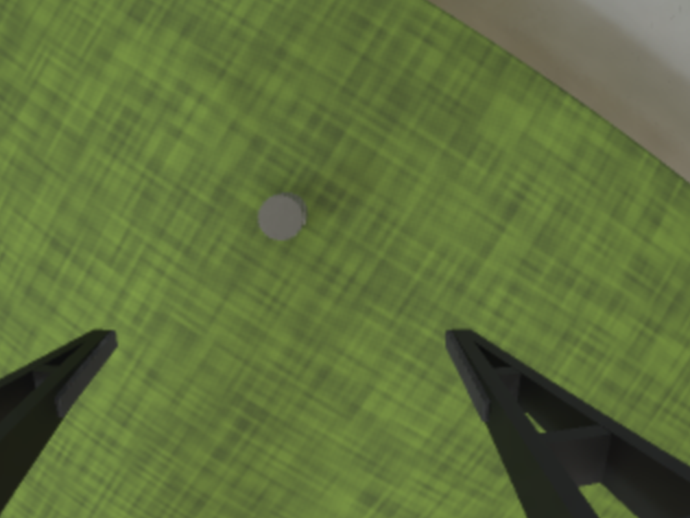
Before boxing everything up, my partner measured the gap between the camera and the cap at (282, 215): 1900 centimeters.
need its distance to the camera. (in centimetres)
Roughly 25.5 centimeters. The 1900 centimeters figure must have the wrong number or unit.
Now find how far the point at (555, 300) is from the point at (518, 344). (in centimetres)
2.8 centimeters.
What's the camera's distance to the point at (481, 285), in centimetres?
28.4 centimeters.
